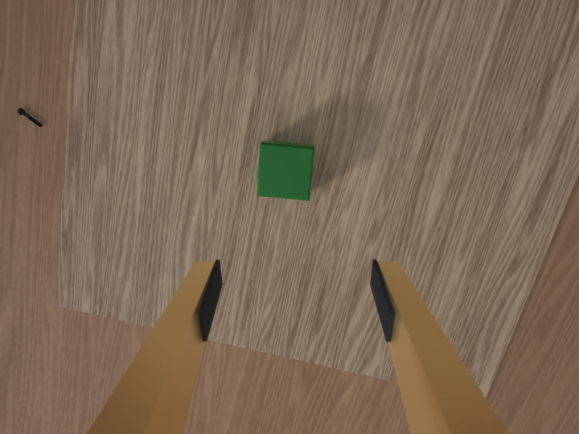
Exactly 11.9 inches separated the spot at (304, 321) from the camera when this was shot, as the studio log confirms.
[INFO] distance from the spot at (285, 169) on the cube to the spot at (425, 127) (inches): 4.2
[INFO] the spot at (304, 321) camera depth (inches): 11.9
